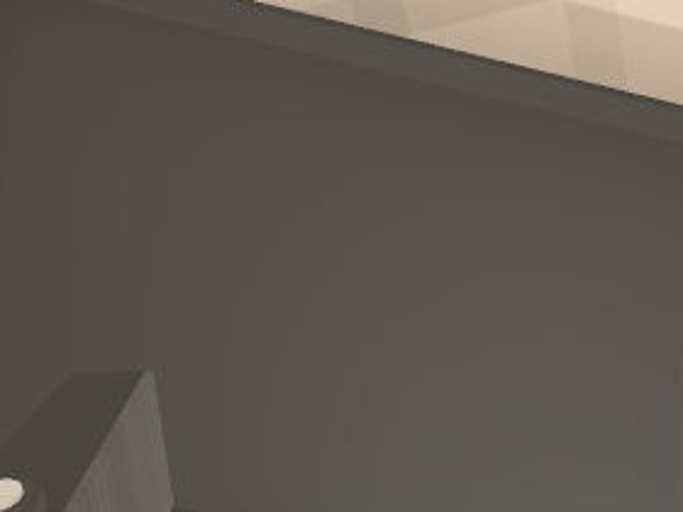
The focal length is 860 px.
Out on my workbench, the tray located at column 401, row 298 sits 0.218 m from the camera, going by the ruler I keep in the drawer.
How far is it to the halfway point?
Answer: 0.109 m
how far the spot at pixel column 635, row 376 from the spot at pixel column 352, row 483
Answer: 0.083 m
